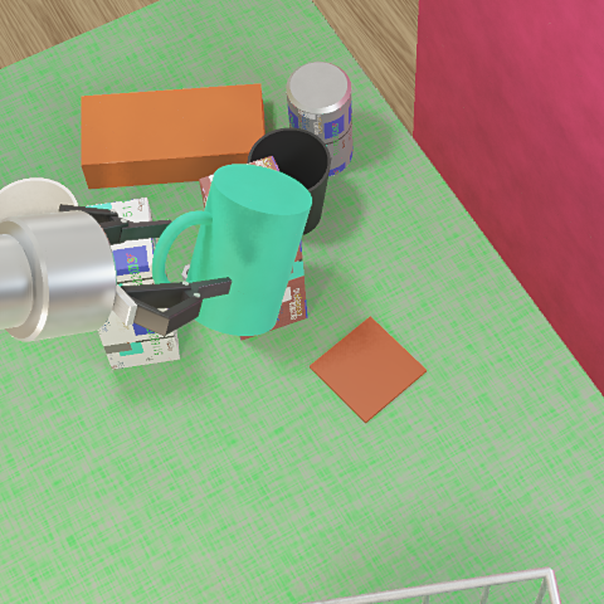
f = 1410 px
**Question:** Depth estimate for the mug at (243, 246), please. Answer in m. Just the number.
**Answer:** 1.017

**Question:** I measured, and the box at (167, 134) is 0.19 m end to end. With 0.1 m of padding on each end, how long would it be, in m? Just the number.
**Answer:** 0.39

